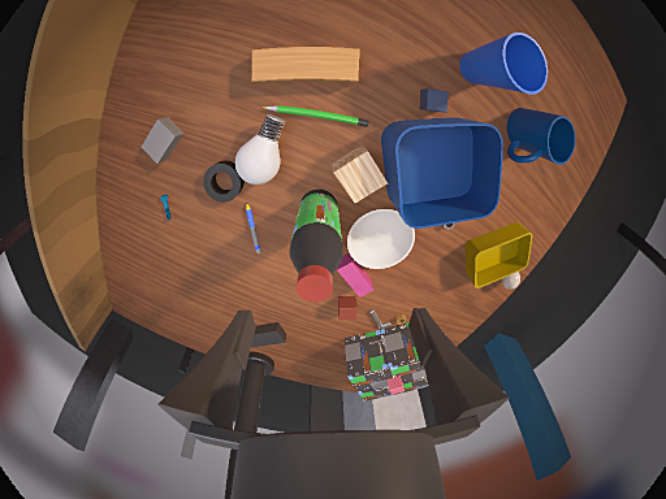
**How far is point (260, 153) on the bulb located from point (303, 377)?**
57.3 cm

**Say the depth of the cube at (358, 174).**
27.3 cm

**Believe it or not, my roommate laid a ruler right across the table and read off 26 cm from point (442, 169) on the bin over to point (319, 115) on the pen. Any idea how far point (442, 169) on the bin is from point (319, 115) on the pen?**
26 cm

